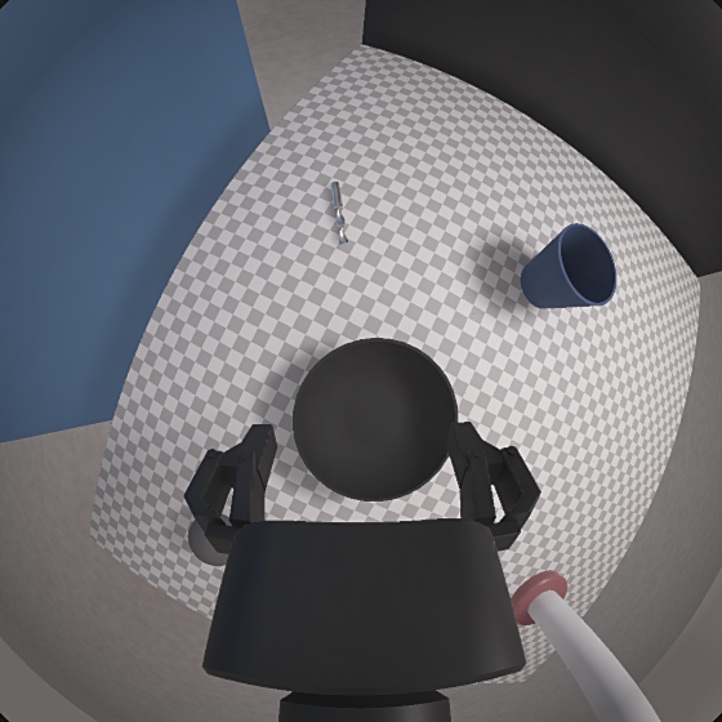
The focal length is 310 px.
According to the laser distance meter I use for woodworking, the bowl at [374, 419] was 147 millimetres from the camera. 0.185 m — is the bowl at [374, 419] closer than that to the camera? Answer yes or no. yes
